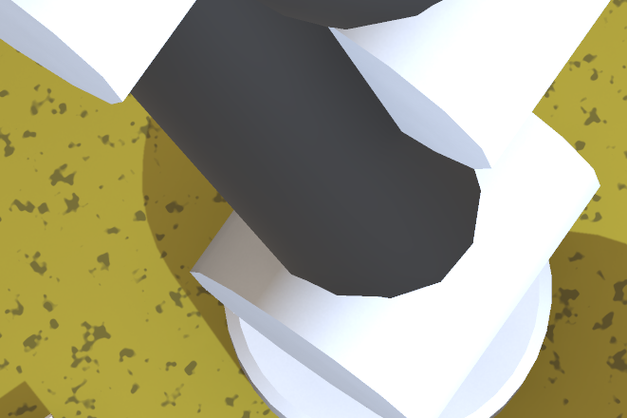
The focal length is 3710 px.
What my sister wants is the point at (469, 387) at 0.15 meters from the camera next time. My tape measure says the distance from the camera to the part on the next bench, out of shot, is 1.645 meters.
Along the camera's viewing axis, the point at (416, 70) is 0.842 meters out.
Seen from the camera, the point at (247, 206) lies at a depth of 0.921 meters.
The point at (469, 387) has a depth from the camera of 1.156 meters.
